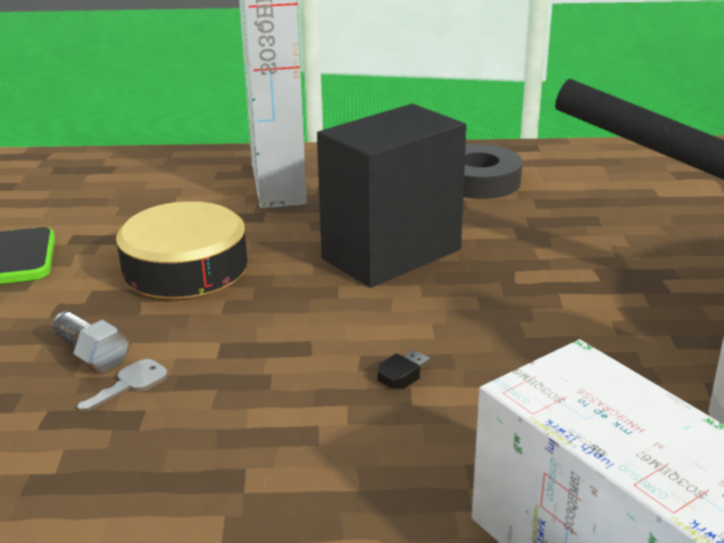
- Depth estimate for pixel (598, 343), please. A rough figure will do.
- Approximately 56 centimetres
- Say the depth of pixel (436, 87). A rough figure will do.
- Approximately 357 centimetres
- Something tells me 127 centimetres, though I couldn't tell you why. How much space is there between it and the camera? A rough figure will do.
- Approximately 357 centimetres
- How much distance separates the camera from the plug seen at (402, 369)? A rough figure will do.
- Approximately 52 centimetres
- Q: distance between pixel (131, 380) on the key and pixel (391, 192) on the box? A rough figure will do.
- Approximately 20 centimetres
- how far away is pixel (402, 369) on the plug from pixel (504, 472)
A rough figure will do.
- Approximately 13 centimetres
